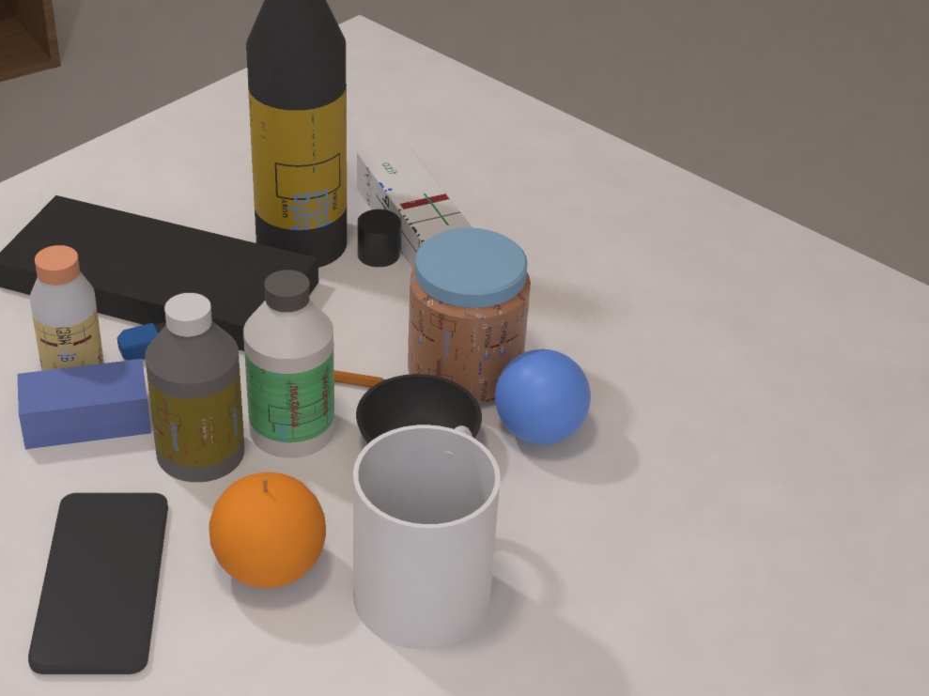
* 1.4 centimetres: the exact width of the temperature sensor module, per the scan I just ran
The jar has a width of 8 centimetres.
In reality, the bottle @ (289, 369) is 6 centimetres wide.
